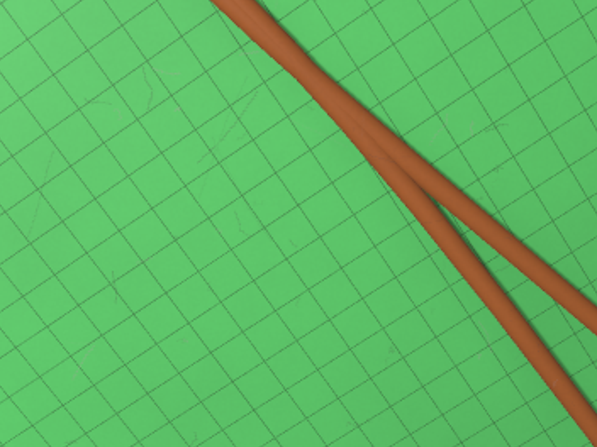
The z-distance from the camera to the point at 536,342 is 18 cm.
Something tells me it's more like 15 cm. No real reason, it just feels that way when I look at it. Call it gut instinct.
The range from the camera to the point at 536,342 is 18 cm.
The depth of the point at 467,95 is 17 cm.
